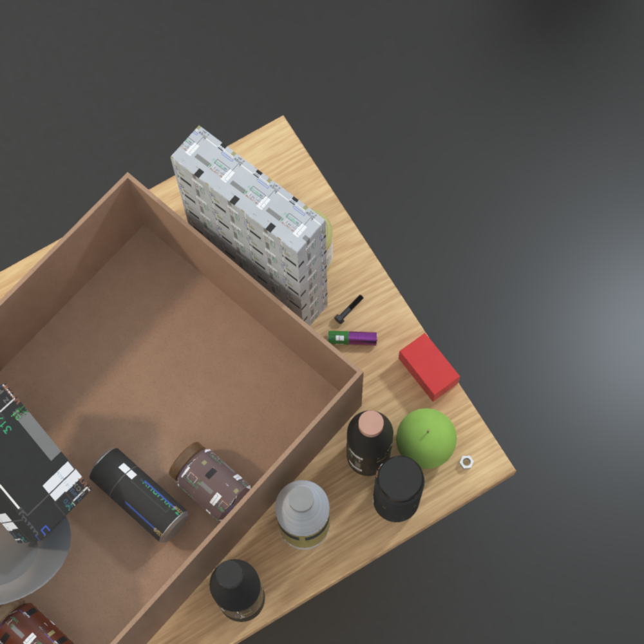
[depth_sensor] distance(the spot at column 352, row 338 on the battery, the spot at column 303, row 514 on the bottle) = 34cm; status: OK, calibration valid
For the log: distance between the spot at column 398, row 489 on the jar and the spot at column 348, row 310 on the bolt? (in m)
about 0.35 metres
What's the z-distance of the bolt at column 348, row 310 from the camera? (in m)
about 2.27 metres
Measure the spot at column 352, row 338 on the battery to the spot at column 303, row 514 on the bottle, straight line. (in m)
0.34 metres
